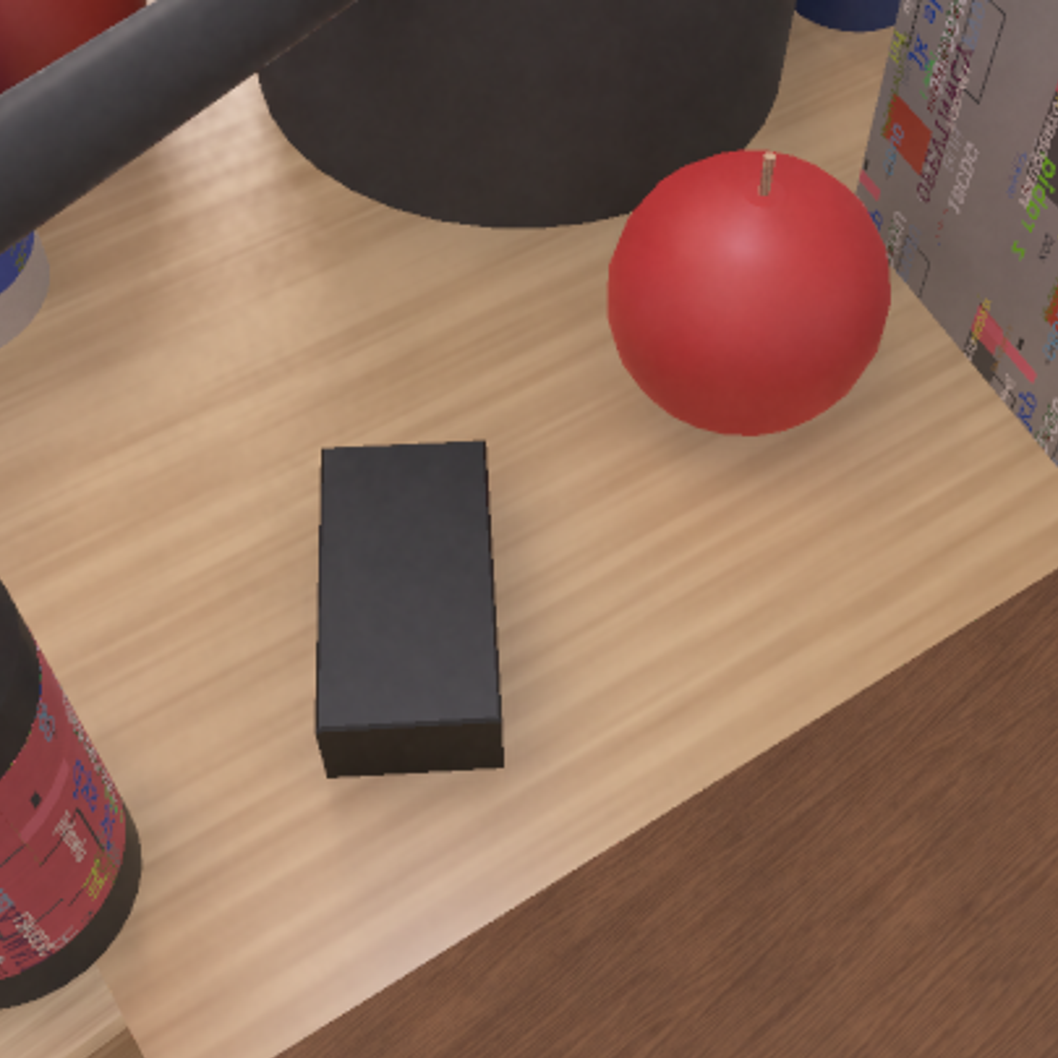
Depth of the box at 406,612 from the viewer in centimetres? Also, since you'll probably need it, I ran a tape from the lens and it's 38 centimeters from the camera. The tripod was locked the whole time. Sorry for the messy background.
38 centimeters.
